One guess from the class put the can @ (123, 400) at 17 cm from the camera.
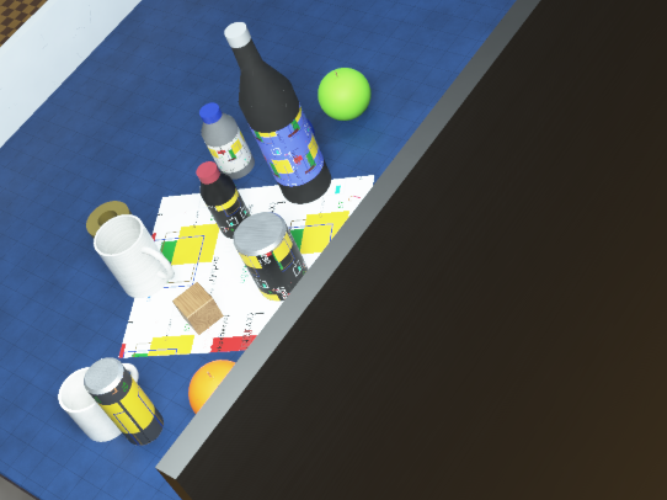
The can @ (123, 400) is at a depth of 146.1 cm.
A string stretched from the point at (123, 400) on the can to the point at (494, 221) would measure 61 cm.
